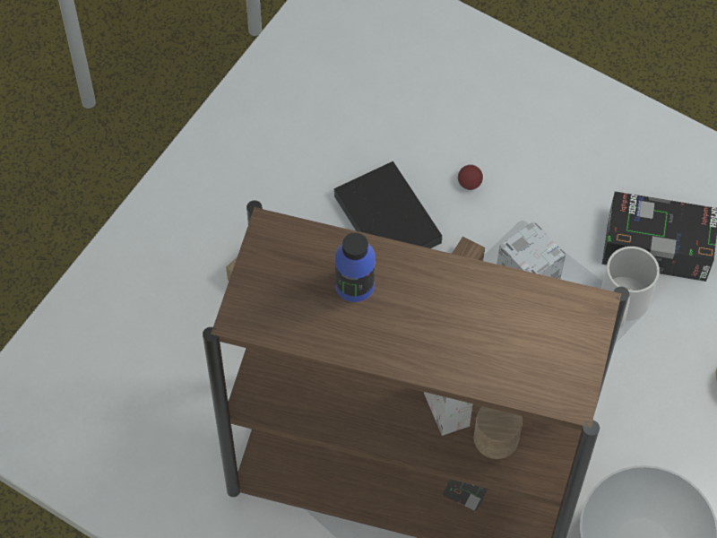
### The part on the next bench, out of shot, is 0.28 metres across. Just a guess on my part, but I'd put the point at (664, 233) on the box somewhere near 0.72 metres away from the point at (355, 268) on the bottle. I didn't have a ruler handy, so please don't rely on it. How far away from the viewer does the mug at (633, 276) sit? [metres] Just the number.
2.75

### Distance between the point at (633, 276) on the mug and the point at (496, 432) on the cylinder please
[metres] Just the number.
0.55

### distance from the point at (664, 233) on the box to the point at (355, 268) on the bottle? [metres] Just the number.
0.77

